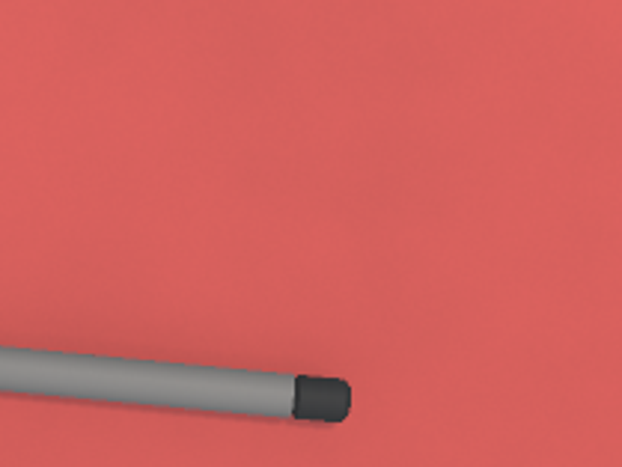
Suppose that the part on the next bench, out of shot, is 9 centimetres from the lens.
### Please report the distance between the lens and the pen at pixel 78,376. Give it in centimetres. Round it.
around 19 centimetres

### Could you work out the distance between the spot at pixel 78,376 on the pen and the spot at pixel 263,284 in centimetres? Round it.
around 3 centimetres

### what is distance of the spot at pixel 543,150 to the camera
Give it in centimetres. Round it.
around 20 centimetres

